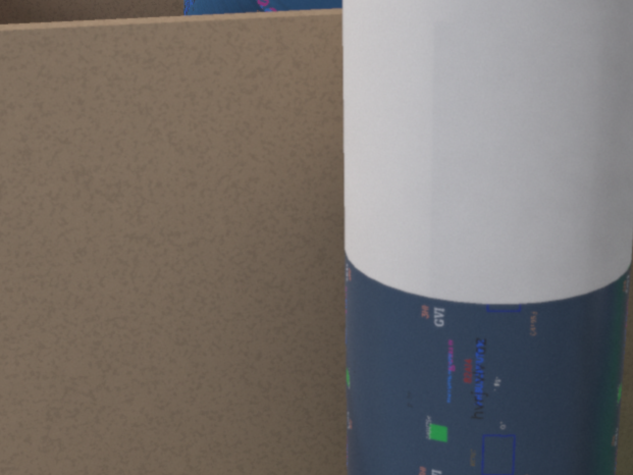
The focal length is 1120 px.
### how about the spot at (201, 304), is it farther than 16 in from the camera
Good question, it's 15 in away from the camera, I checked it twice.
Nope.

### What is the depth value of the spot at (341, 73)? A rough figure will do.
Depth: 14 in.

